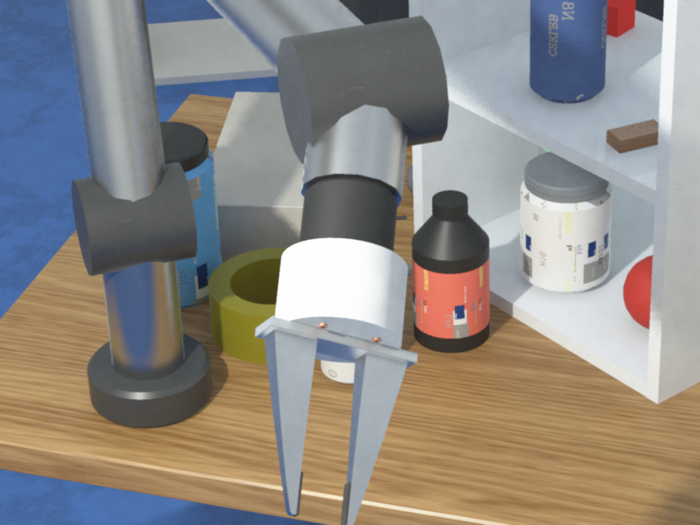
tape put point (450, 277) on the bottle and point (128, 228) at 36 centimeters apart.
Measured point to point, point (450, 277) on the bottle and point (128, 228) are 36 centimeters apart.
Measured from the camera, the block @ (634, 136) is 209 centimeters away.
